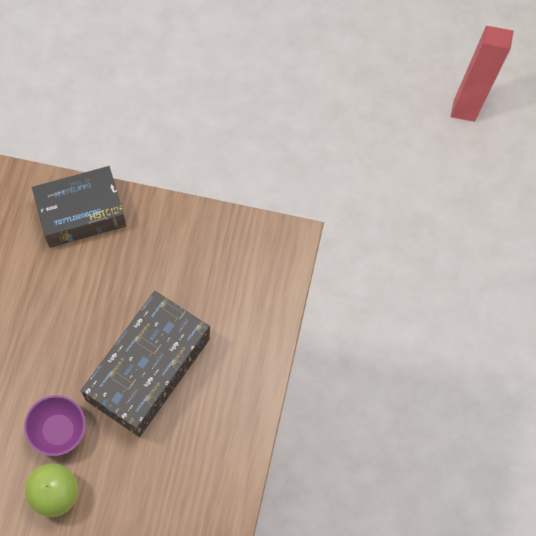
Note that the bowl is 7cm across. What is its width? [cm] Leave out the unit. 7
